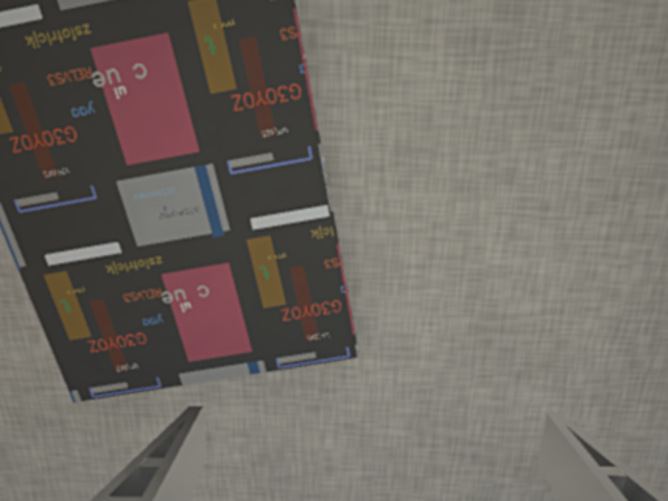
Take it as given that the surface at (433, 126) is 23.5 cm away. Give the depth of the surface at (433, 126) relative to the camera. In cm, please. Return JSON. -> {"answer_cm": 23.5}
